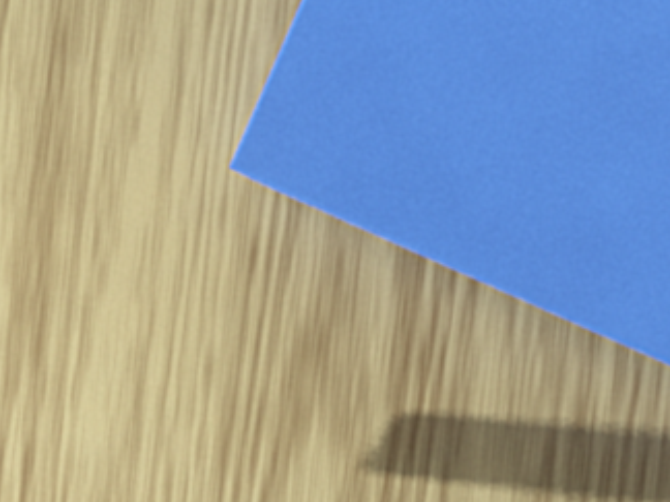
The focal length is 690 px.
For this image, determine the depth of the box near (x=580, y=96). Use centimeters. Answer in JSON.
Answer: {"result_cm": 11.5}
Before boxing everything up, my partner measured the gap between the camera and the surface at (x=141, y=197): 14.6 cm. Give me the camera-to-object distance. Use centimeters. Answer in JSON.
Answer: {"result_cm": 14.6}
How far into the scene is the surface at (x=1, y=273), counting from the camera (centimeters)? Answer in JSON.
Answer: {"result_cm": 14.8}
